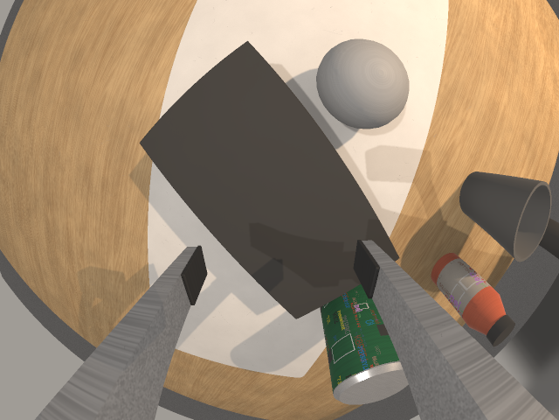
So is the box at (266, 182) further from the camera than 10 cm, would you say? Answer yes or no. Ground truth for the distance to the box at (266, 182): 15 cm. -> Yes
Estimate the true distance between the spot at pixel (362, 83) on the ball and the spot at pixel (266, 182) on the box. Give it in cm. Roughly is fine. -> Approximately 9 cm
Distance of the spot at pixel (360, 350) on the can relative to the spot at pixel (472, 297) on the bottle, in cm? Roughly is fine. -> Approximately 14 cm
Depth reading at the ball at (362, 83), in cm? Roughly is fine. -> Approximately 11 cm
